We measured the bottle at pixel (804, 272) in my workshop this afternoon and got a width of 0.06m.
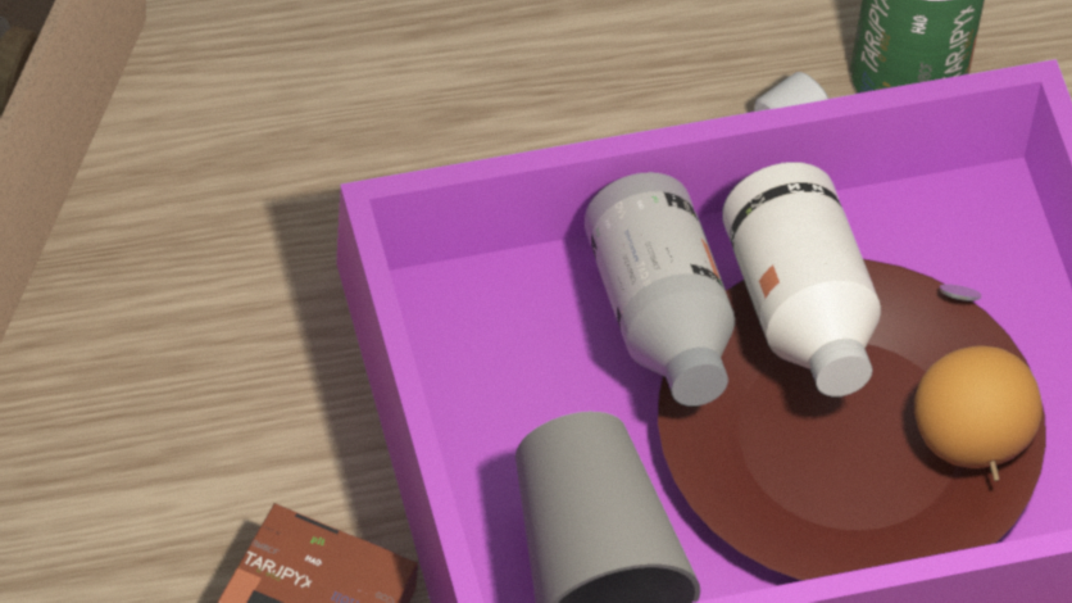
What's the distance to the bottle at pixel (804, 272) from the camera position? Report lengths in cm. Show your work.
Real size: about 6.0 cm (as stated)
Opposite edges: (752, 301), (862, 259)
Size in the image = sqrt((862 - 752)^2 + (301 - 259)^2) = 118 px
Focal length: about 5570 px
Depth = focal length * real size / size in the image = 5570 * 6.0 / 118 = 283.2 cm
